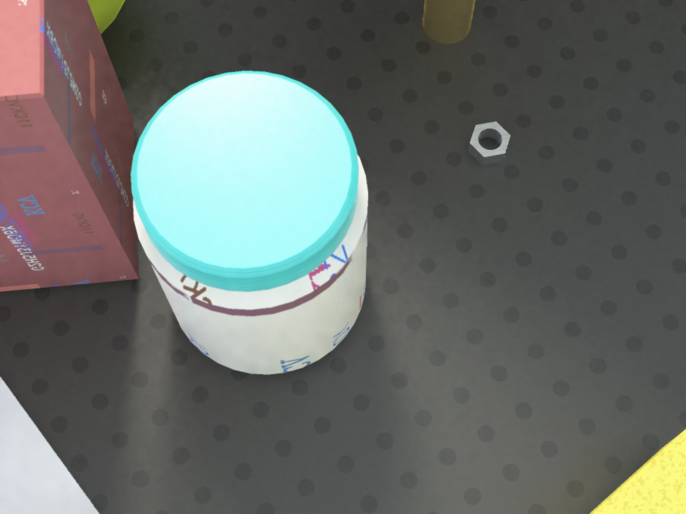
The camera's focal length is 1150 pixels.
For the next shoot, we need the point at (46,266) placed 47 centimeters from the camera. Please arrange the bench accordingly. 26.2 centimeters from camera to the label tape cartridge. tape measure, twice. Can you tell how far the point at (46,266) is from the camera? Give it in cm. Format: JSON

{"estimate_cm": 37.4}

